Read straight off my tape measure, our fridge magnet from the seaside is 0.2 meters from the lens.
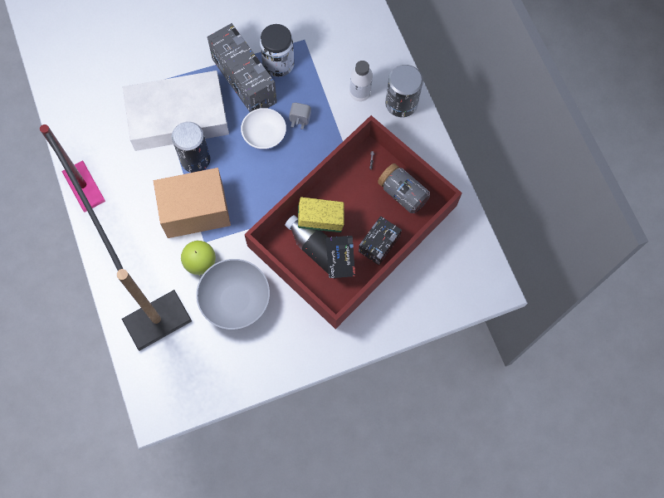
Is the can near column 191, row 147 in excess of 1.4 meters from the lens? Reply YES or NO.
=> YES
